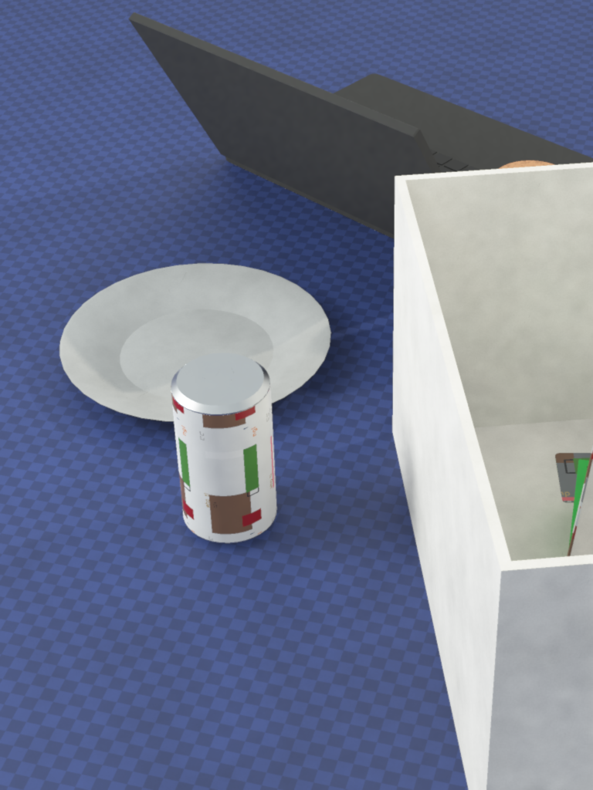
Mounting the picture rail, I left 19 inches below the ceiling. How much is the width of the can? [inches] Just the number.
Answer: 2.6
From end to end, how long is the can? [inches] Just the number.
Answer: 5.2
